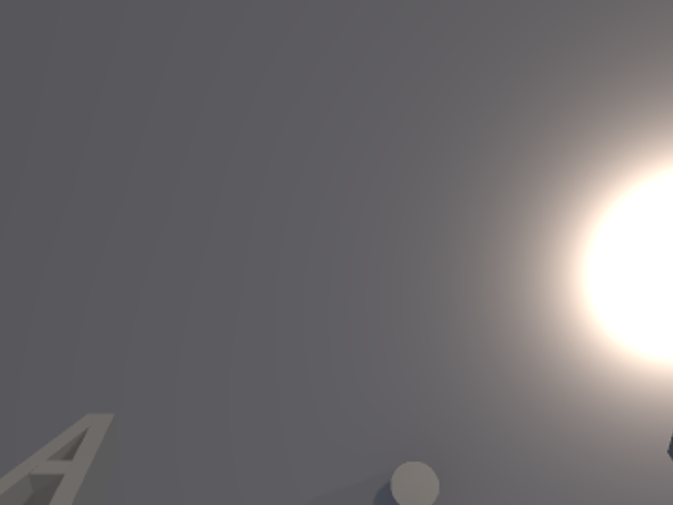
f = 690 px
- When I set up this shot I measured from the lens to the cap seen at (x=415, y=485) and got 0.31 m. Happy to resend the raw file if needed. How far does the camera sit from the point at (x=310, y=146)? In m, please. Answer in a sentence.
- The distance from the camera to the point at (x=310, y=146) is 0.407 meters.
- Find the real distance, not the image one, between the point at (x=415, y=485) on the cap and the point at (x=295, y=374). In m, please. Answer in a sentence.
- A string stretched from the point at (x=415, y=485) on the cap to the point at (x=295, y=374) would measure 0.089 meters.
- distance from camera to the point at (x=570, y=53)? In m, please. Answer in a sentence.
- The range from the camera to the point at (x=570, y=53) is 0.4 meters.
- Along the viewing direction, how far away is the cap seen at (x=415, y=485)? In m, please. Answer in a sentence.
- The range from the camera to the cap seen at (x=415, y=485) is 0.31 meters.
